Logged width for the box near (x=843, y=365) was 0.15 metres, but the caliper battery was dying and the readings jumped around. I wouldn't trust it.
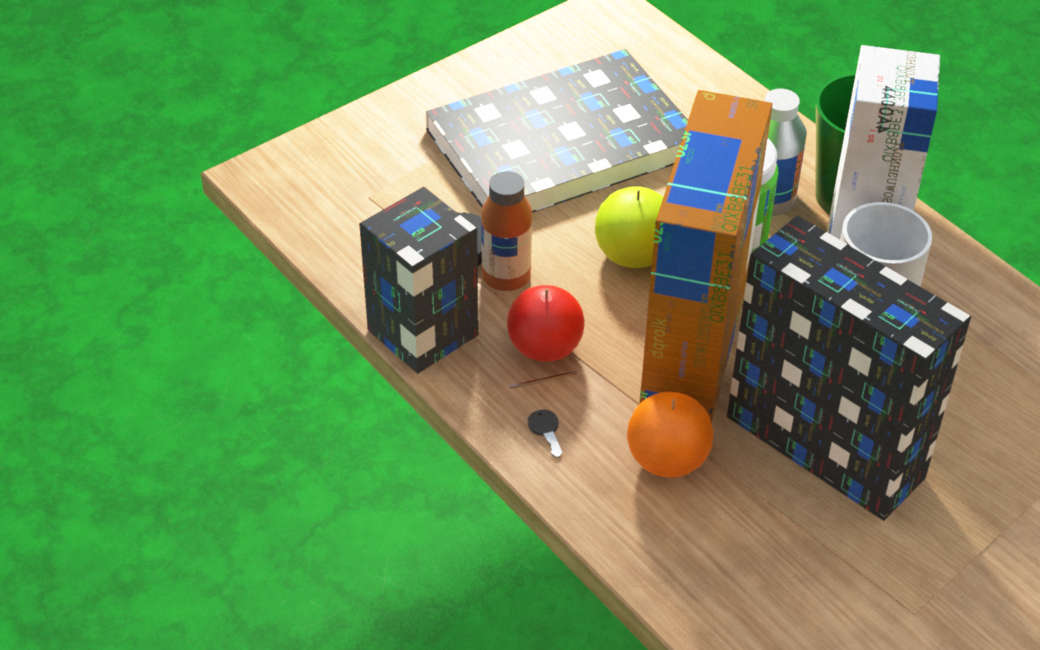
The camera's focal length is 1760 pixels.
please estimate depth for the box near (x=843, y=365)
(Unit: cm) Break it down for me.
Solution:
Actual span ≈ 17.3 cm
Edge pixels: (742, 310), (939, 425)
Span in pixels = sqrt((939 - 742)^2 + (425 - 310)^2) = 228 px
Depth = focal length * actual span / span in pixels = 1760 * 17.3 / 228 = 133.5 cm
